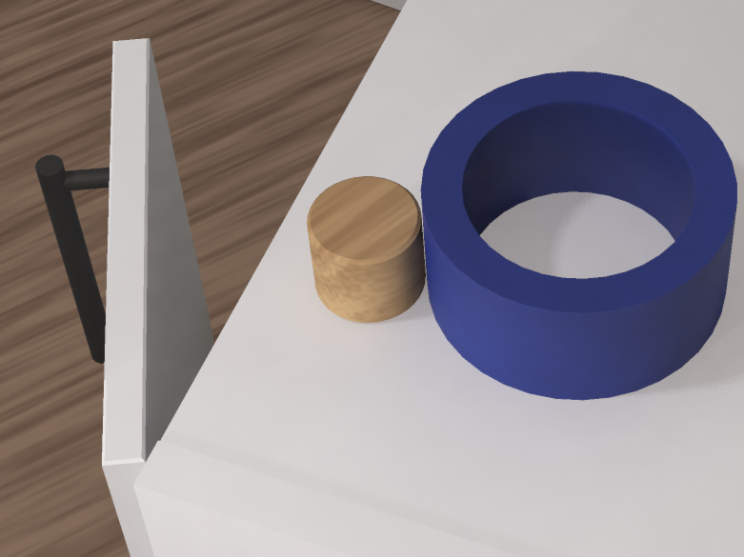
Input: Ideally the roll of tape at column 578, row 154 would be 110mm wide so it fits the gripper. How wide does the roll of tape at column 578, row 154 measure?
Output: Roughly 98mm.
